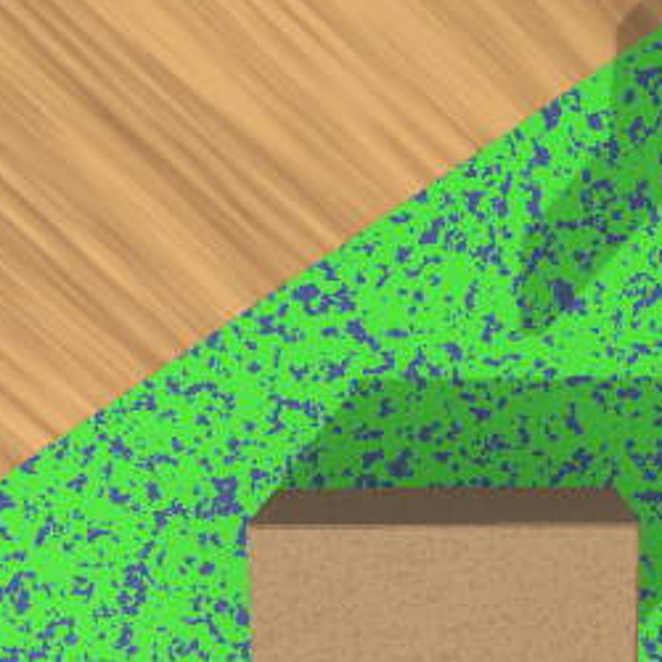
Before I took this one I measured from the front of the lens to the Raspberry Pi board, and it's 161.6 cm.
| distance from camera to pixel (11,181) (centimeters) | 27.7 |
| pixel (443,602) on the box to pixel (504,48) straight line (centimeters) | 11.9 |
